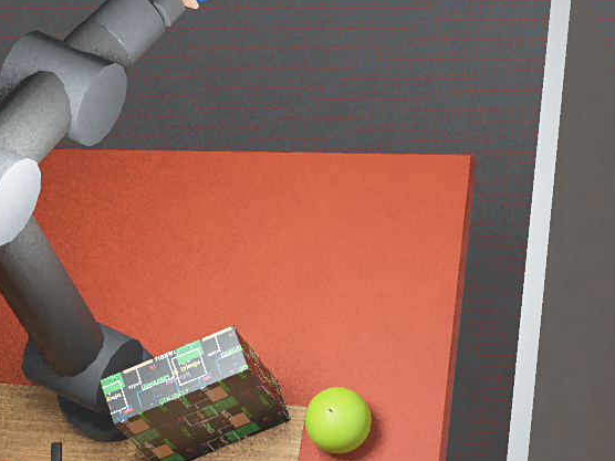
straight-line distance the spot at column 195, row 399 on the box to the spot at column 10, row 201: 0.41 meters
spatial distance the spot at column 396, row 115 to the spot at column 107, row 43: 1.4 meters
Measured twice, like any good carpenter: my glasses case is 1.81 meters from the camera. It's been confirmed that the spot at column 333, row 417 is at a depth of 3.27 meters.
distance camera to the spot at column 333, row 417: 3.27 meters
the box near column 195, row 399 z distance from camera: 3.21 meters
